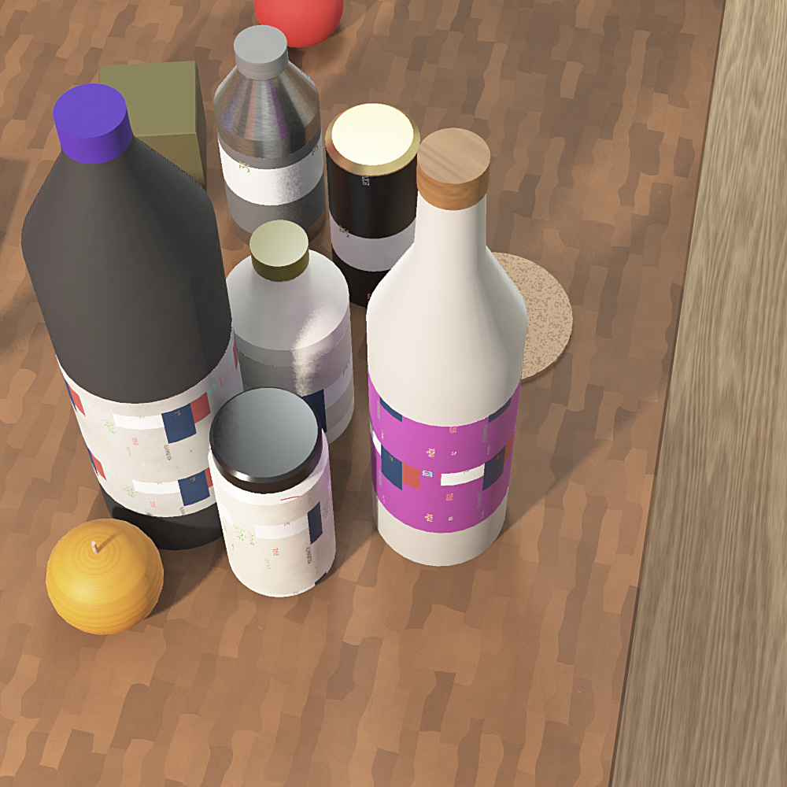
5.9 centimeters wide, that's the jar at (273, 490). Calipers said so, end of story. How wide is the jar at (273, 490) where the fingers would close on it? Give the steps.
True span ≈ 5.9 cm (from the question)
No estimate is needed, so the answer is 5.9 cm.
